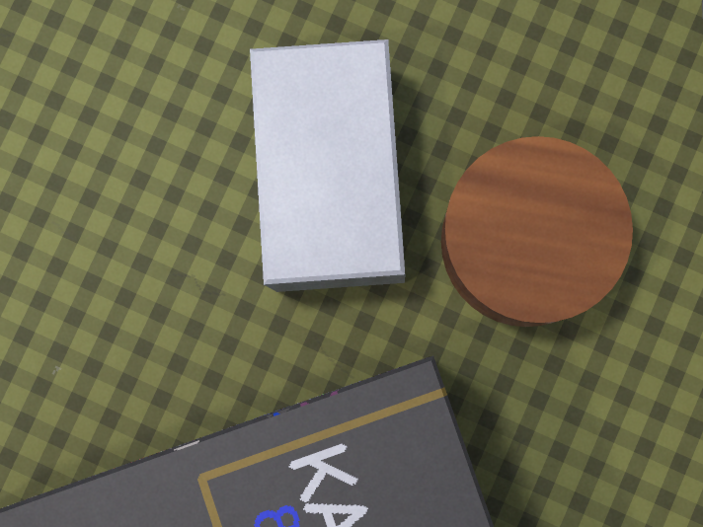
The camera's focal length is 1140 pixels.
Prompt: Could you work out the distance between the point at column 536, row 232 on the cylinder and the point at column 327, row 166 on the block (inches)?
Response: 2 inches

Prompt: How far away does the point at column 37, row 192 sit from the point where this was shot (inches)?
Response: 12 inches

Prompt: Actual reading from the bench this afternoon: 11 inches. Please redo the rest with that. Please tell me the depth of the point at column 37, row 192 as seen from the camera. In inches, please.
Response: 11 inches

